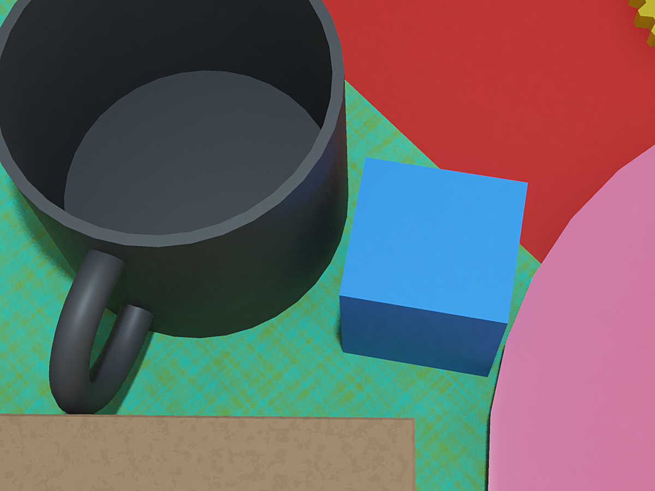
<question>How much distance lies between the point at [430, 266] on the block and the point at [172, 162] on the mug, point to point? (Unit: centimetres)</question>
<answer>10.6 cm.</answer>
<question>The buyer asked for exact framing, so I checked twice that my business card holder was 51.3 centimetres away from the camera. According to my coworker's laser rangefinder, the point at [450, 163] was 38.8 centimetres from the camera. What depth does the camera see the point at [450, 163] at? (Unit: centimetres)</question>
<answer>38.8 cm.</answer>
